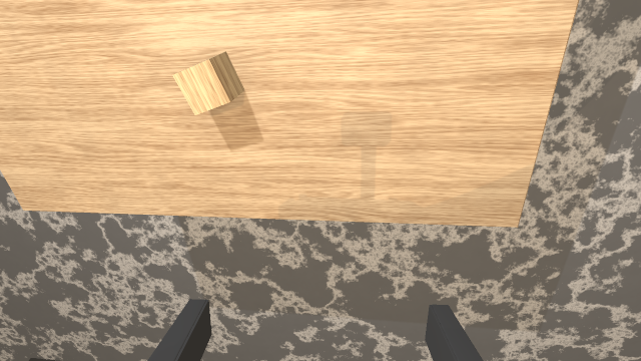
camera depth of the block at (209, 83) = 363 mm
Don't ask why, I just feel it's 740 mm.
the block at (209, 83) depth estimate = 363 mm
